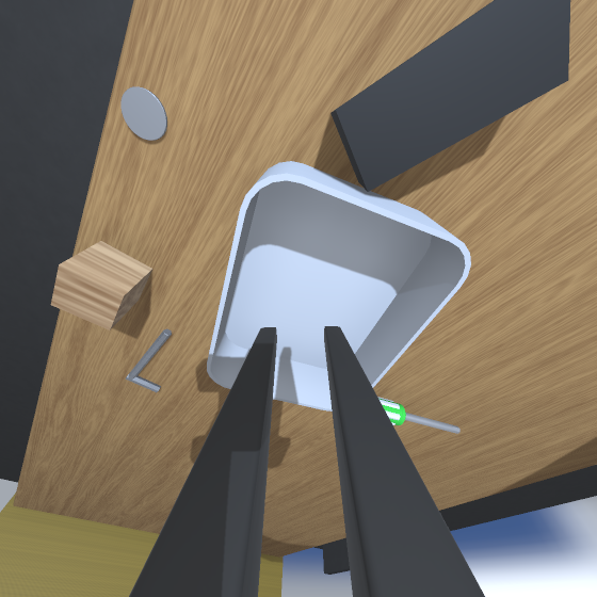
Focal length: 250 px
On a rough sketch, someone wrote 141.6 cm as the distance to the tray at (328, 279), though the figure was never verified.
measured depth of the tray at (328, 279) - 18.2 cm
